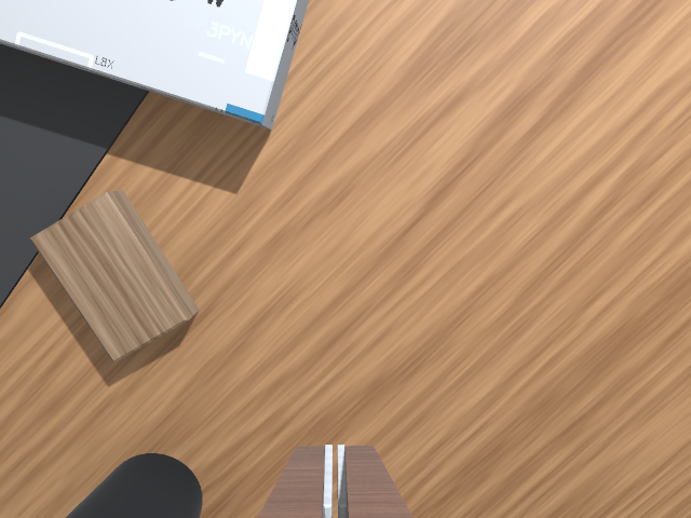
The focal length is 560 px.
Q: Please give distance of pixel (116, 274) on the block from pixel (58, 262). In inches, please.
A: approximately 1 inch
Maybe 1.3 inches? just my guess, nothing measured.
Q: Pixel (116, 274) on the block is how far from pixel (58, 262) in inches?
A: approximately 1 inch
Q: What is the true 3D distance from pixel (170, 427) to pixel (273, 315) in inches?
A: approximately 3.2 inches
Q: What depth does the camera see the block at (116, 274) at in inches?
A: approximately 10 inches
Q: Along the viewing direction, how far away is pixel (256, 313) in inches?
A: approximately 11 inches
